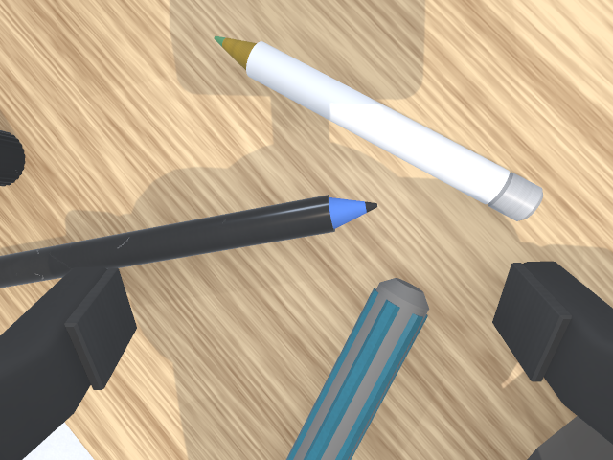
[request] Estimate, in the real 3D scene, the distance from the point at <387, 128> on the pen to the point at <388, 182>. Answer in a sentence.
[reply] The point at <387, 128> on the pen and the point at <388, 182> are 16 mm apart.
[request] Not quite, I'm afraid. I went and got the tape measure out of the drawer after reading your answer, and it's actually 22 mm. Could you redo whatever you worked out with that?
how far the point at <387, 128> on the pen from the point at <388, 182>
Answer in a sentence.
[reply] The distance from the point at <387, 128> on the pen to the point at <388, 182> is 22 mm.
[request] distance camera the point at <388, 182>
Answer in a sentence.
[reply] The camera is separated from the point at <388, 182> by 138 mm.
